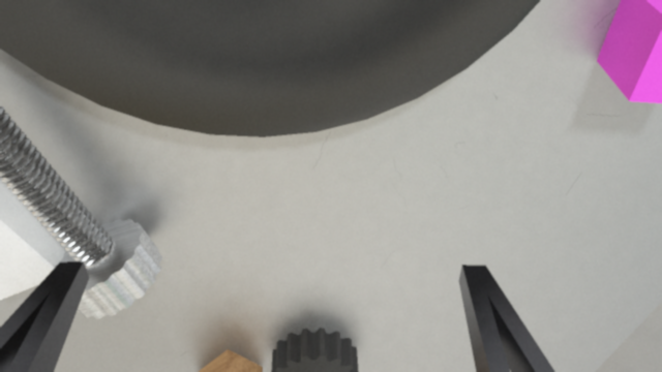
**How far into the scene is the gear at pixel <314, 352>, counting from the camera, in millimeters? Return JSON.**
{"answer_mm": 288}

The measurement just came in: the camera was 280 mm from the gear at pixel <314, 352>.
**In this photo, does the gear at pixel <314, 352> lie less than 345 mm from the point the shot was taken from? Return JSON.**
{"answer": true}

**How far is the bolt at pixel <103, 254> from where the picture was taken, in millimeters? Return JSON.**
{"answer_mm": 221}

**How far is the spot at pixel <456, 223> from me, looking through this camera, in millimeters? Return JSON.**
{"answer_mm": 247}

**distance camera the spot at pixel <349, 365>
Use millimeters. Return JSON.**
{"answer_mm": 281}

